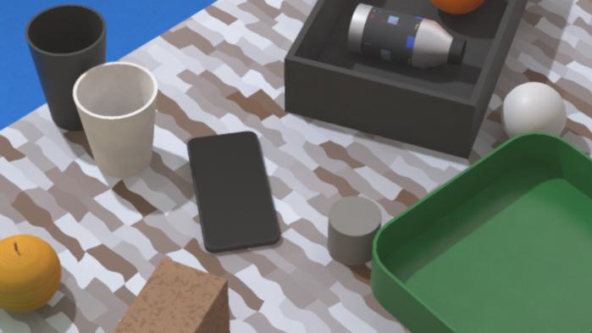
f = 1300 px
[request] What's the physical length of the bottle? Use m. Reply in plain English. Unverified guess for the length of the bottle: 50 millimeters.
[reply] Roughly 0.13 m.
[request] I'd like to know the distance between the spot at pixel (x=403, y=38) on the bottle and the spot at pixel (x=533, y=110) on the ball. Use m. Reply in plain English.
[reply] They're about 0.17 m apart.
